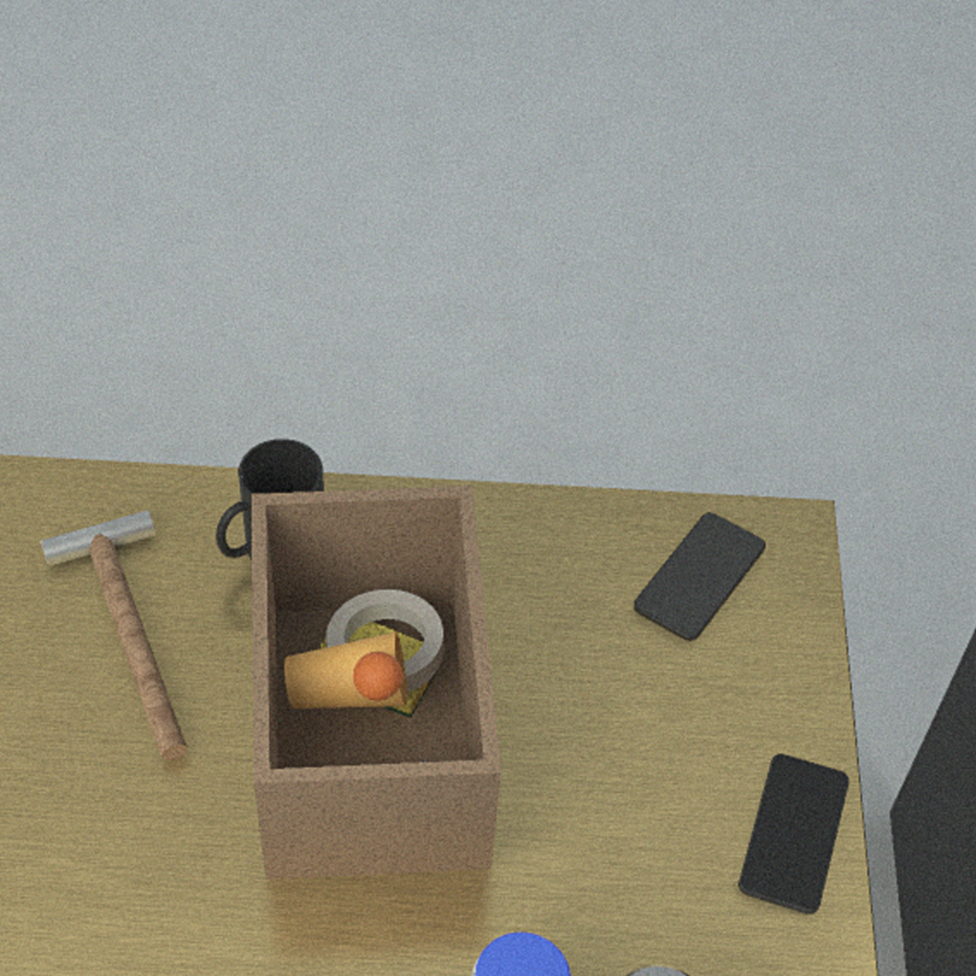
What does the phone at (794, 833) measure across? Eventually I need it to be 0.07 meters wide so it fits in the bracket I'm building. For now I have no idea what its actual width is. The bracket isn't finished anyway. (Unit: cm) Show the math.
Depth ≈ 160.1 cm
Edges: (754, 822), (834, 844)
Apparent size = sqrt((834 - 754)^2 + (844 - 822)^2) = 83 px
Focal length ≈ 1790 px
True size = depth * apparent size / focal length = 160.1 * 83 / 1790 = 7.4 cm
